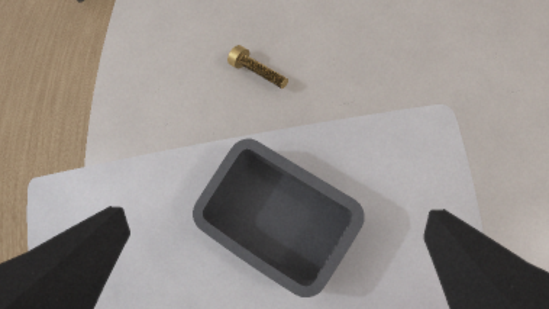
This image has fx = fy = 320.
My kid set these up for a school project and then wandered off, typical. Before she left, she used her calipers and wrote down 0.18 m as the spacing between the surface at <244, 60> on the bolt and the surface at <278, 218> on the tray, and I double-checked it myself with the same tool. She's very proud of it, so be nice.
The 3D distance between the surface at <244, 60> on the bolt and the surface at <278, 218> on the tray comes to 0.18 m.
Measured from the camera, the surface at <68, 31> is 2.177 m away.
